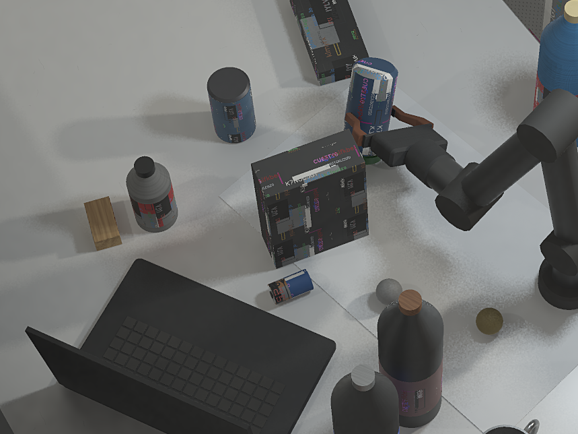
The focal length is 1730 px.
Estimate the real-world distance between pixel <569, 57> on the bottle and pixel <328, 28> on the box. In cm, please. 46 centimeters
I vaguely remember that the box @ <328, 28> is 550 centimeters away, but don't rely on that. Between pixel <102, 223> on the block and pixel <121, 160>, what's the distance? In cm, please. 13 centimeters
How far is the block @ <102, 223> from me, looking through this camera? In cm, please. 264 centimeters
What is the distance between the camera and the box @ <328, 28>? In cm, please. 278 centimeters
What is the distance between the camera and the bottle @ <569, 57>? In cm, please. 247 centimeters
